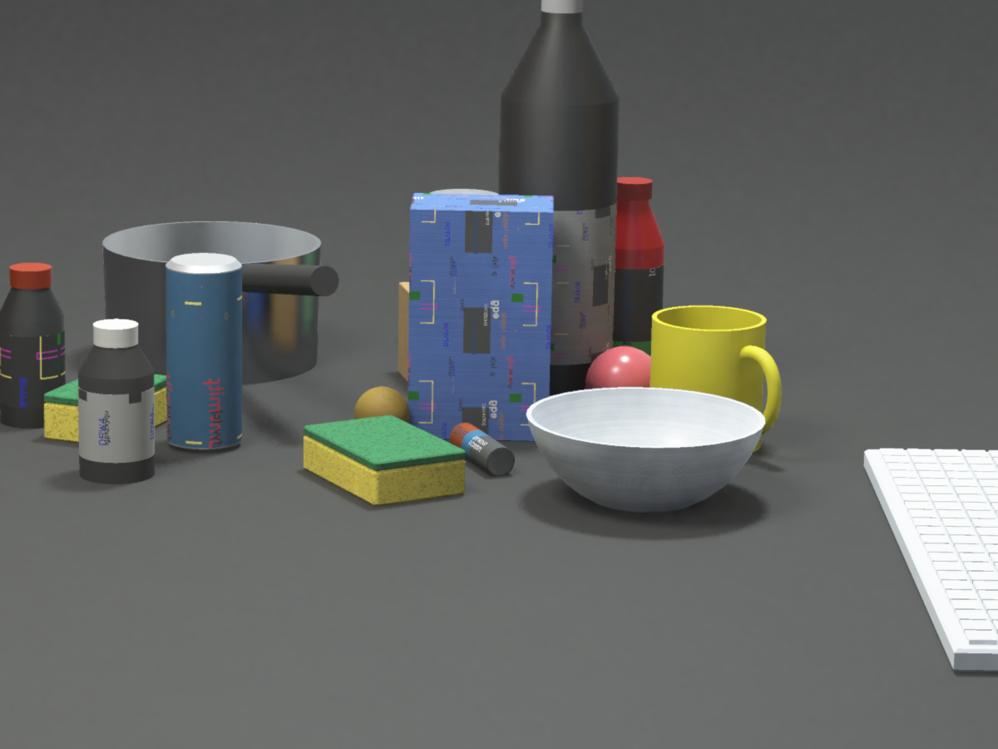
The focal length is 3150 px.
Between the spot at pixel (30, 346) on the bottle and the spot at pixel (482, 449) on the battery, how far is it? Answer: 0.34 m
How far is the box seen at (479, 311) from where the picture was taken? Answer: 2.24 m
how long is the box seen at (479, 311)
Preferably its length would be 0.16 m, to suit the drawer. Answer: 0.17 m
